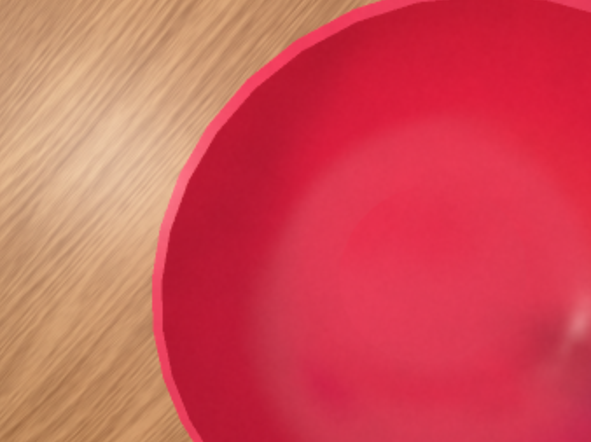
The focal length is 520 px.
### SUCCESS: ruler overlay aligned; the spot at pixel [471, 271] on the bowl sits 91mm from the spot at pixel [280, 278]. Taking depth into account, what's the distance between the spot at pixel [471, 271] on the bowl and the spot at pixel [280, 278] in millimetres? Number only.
91

